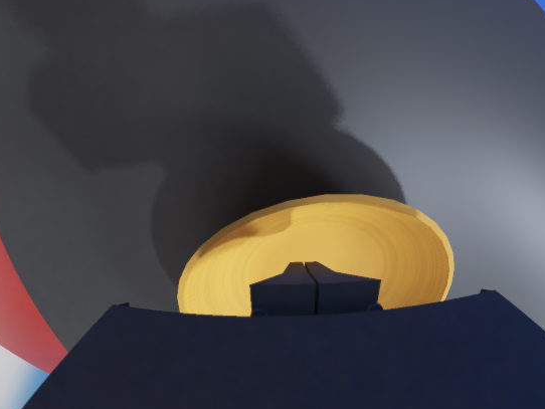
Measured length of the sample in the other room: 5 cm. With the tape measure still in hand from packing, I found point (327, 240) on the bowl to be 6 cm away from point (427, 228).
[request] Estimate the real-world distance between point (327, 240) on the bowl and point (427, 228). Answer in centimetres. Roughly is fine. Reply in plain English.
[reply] The Euclidean distance from point (327, 240) on the bowl to point (427, 228) measures 6 cm.
